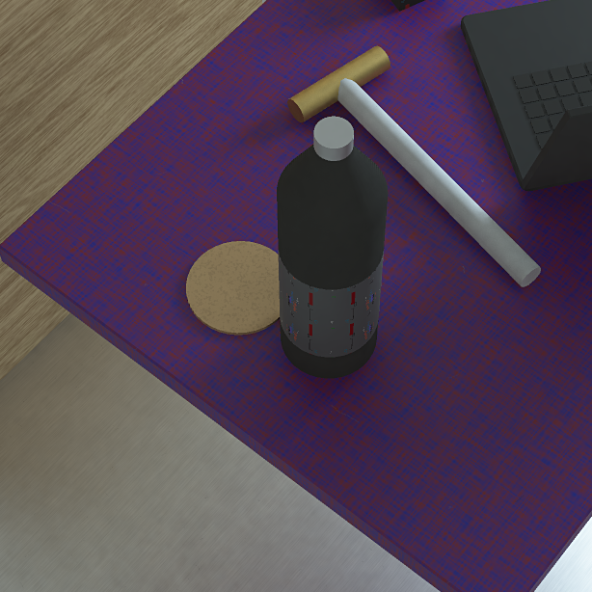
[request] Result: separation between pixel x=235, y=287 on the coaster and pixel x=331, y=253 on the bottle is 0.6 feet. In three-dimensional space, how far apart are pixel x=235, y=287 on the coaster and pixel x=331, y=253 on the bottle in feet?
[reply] 0.6 feet
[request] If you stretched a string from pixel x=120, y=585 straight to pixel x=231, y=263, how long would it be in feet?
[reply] It comes to 2.2 feet.
